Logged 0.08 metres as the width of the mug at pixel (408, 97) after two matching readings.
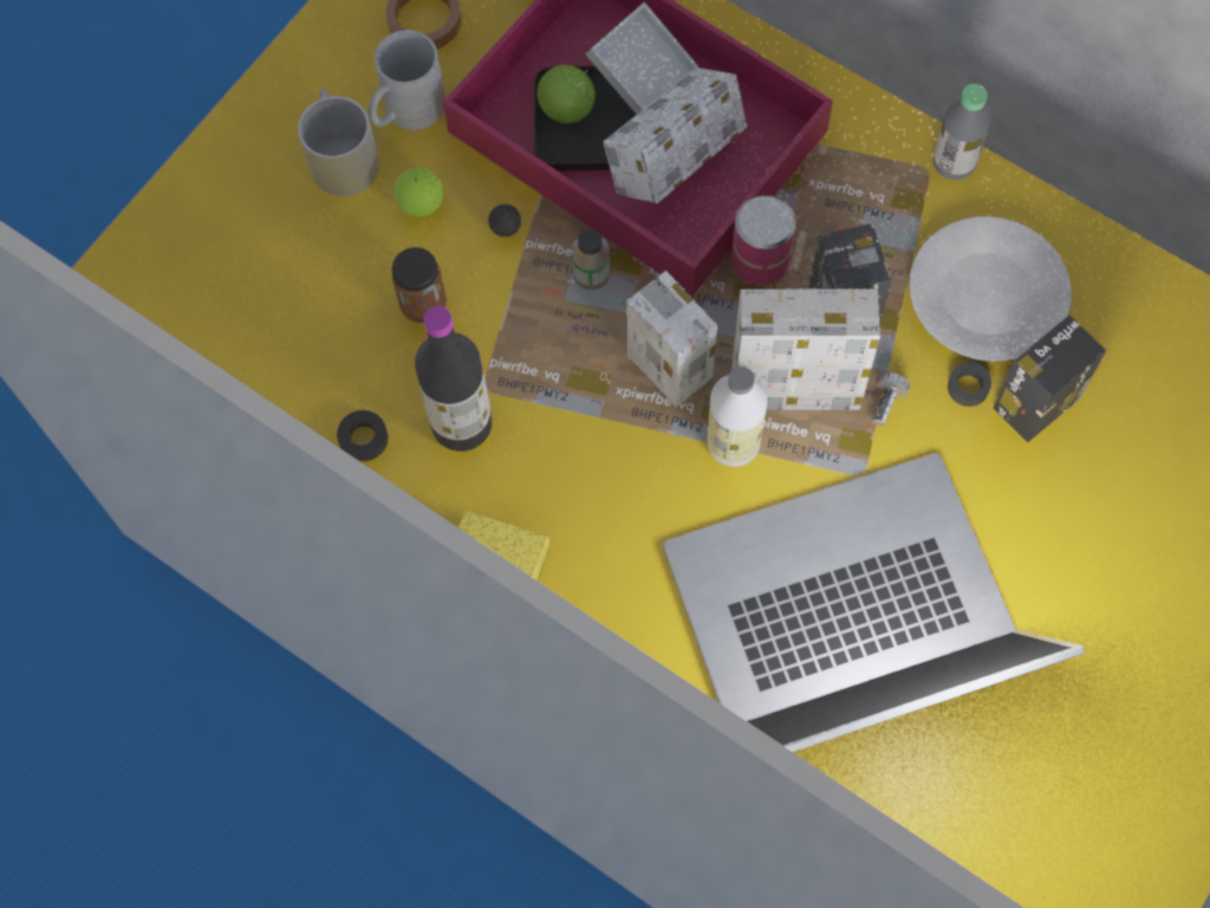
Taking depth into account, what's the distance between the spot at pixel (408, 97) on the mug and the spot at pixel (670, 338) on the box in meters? roughly 0.47 metres
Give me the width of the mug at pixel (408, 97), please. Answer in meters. 0.08 metres
